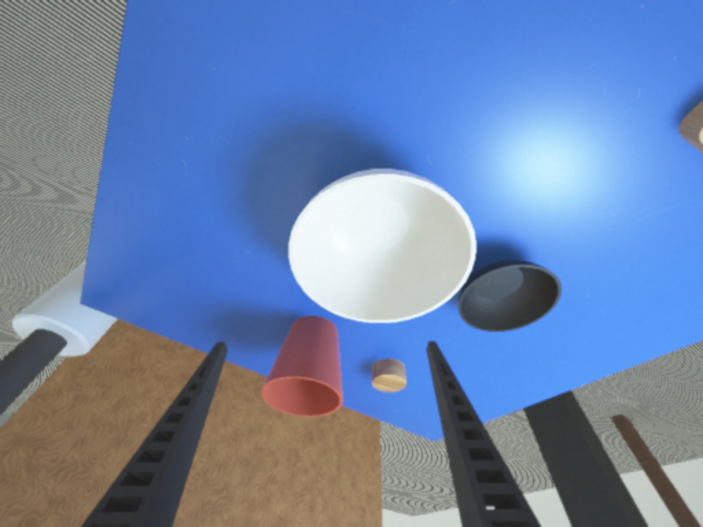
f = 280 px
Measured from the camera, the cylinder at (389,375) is 39 centimetres away.
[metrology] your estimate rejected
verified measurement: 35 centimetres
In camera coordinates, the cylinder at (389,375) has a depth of 35 centimetres.
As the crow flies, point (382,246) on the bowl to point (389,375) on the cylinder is 18 centimetres.
